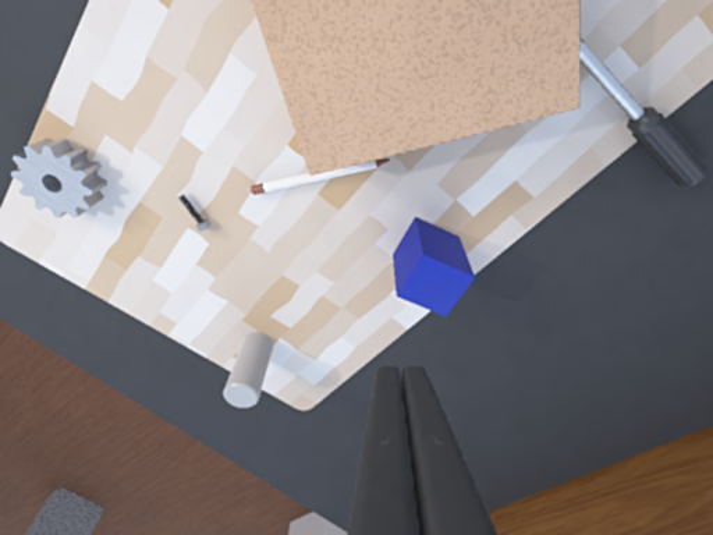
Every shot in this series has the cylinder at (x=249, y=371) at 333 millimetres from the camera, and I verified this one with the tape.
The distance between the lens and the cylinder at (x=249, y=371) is 333 millimetres.
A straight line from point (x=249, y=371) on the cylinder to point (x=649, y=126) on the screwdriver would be 321 millimetres long.
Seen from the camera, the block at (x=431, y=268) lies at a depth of 267 millimetres.
